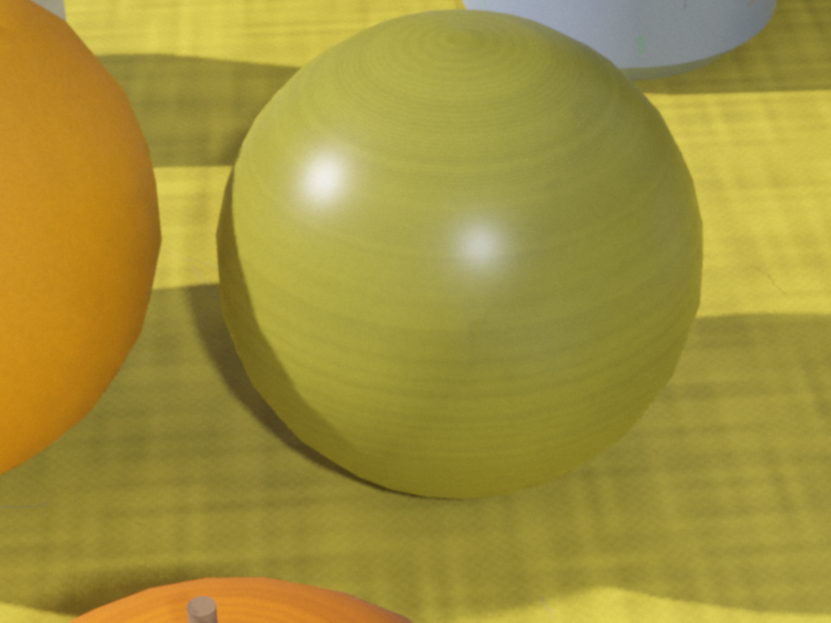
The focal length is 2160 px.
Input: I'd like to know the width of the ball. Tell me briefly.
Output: Roughly 6.4 centimeters.
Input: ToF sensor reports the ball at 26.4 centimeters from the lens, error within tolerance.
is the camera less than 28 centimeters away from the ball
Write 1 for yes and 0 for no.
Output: 1
